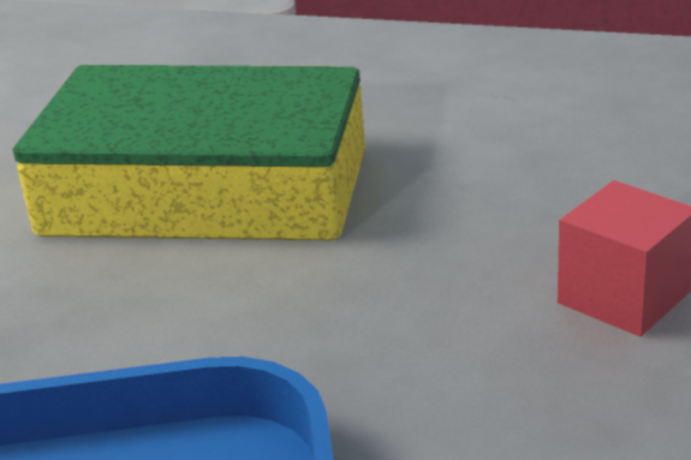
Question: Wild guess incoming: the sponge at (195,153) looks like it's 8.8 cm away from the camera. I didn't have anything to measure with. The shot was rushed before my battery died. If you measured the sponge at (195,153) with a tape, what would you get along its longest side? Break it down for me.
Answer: Depth: about 46.2 cm
Edge pixels: (12, 150), (363, 153)
Size in pixels = sqrt((363 - 12)^2 + (153 - 150)^2) = 351 px
Focal length: about 1240 px
True size = depth * size in pixels / focal length = 46.2 * 351 / 1240 = 13.1 cm
